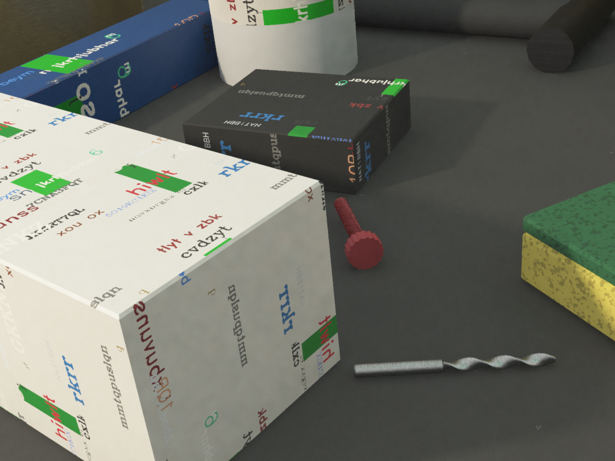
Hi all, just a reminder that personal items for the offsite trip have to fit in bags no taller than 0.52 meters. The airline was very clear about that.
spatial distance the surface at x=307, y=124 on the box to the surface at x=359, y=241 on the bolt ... 0.09 meters
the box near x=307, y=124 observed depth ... 0.39 meters
